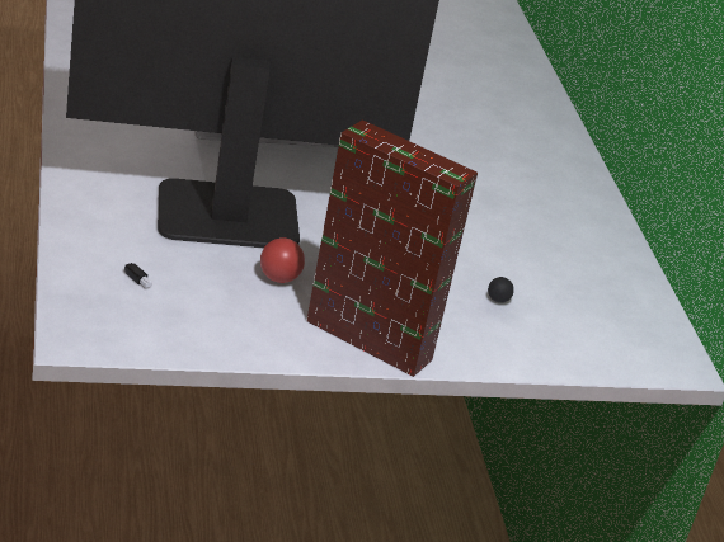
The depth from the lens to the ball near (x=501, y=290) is 2.34 metres.
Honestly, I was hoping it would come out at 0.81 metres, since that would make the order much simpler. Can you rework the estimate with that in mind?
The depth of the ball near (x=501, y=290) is 2.34 metres.
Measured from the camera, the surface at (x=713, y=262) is 2.35 metres away.
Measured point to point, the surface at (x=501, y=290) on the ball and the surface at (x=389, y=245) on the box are 0.3 metres apart.
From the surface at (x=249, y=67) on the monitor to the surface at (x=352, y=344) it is 0.43 metres.
